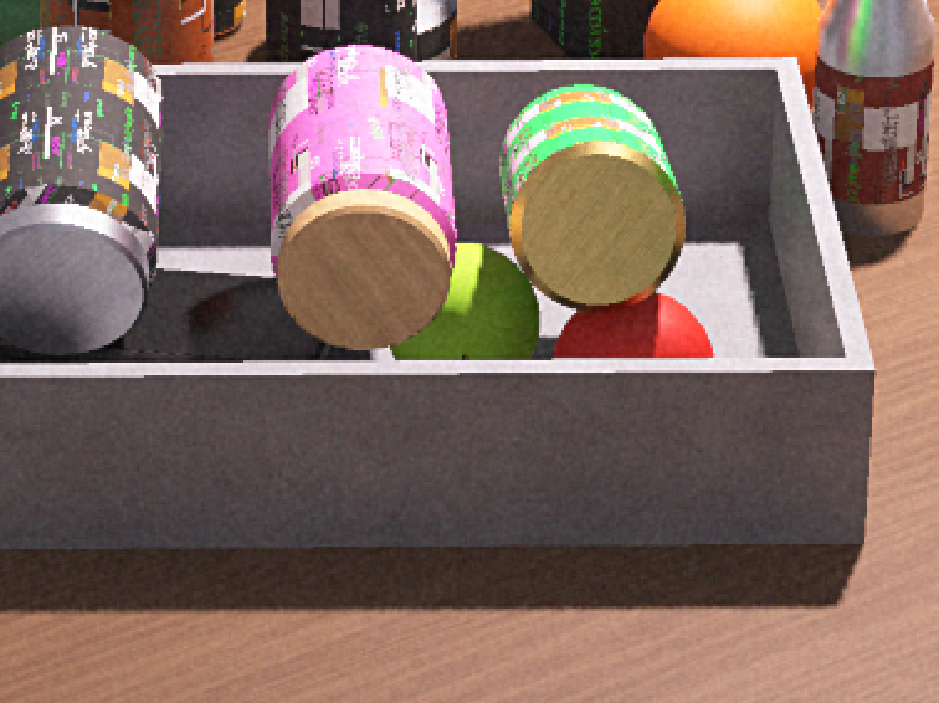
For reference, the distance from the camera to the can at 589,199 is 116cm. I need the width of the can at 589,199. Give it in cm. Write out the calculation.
Depth = 116.0 cm, as given
Edges: (510, 225), (670, 172)
Apparent span = sqrt((670 - 510)^2 + (225 - 172)^2) = 169 px
Focal length: about 4260 px
True span = depth * apparent span / focal length = 116.0 * 169 / 4260 = 4.6 cm
